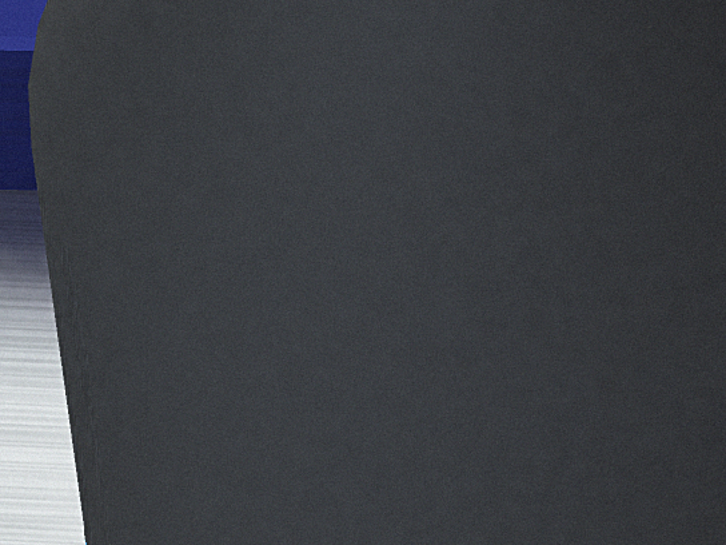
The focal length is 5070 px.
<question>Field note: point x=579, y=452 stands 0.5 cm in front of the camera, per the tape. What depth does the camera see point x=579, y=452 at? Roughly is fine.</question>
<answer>0.5 cm can't be right. It looks like about 0.5 m.</answer>
